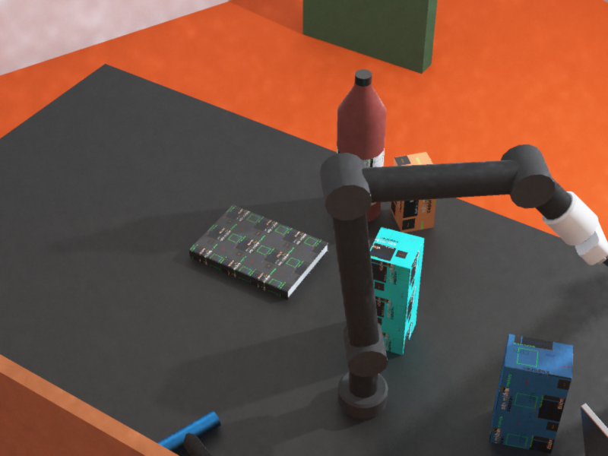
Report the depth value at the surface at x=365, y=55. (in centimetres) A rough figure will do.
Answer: About 399 cm
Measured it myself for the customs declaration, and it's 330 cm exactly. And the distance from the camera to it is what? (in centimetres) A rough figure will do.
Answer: 330 cm
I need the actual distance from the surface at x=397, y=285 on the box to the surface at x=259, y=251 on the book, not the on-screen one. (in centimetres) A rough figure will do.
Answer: About 29 cm
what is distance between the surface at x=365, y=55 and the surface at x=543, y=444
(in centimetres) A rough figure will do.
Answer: About 223 cm
